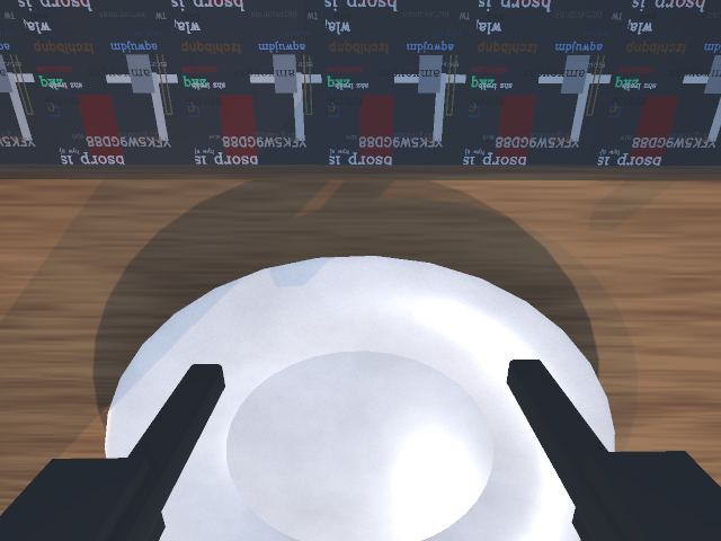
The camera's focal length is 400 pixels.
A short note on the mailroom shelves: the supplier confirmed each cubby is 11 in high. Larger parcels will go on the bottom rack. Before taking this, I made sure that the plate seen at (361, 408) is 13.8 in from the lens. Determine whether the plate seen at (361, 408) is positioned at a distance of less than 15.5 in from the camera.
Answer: yes
